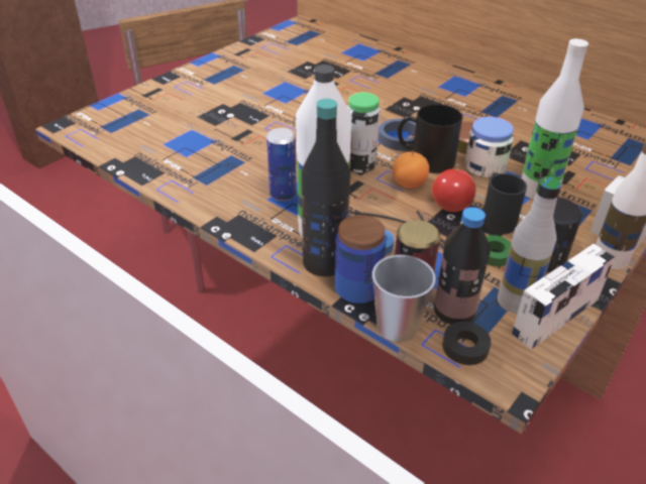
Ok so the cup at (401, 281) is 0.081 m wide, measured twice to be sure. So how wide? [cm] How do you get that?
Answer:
Actual span ≈ 8.1 cm (from the question)
No estimate is needed, so the answer is 8.1 cm.
